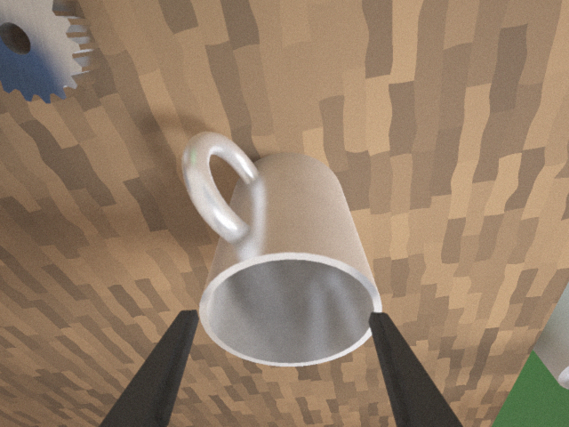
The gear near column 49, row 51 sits 0.122m from the camera.
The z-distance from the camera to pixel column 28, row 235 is 0.2m.
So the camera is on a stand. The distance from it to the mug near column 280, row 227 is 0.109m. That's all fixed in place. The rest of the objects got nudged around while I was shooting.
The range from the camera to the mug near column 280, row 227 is 0.109m.
